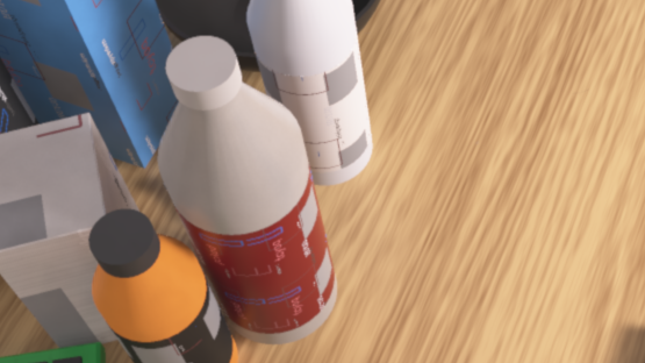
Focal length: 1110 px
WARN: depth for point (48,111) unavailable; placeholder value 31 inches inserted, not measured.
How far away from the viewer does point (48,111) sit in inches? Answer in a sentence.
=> That's 28.2 inches.
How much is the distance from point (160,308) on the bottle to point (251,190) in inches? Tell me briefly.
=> Somewhere around 3.1 inches.
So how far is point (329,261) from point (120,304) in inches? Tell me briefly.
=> About 5.2 inches.
